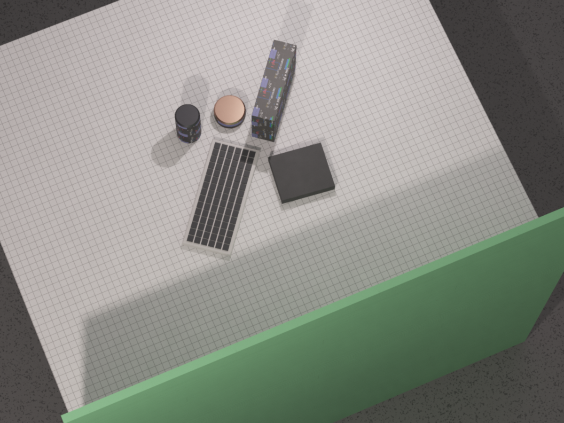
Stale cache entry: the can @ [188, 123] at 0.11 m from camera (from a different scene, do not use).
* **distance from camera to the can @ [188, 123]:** 4.58 m
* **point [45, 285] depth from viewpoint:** 4.56 m
